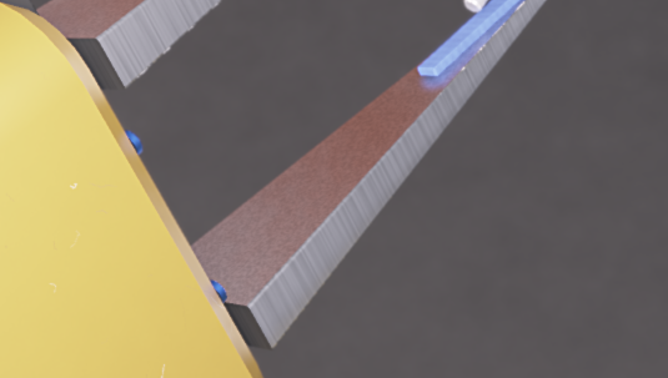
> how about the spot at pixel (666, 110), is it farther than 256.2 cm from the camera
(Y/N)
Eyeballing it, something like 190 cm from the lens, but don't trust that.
N
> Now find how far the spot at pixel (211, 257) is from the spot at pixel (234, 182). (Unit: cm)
It's about 137.6 cm.
